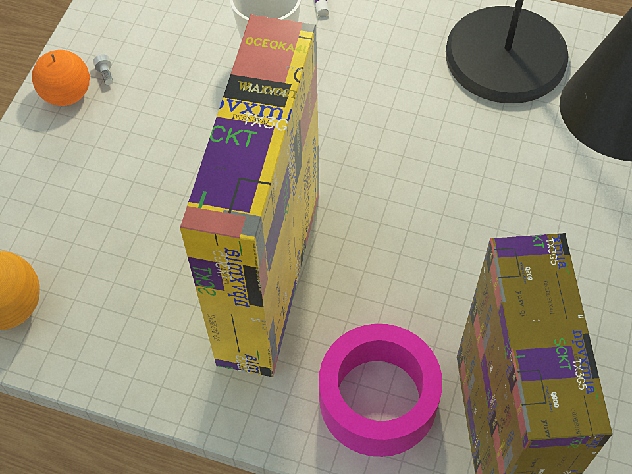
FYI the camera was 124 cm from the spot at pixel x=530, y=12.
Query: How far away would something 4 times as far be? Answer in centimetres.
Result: 496
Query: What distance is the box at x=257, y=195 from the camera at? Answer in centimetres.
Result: 79
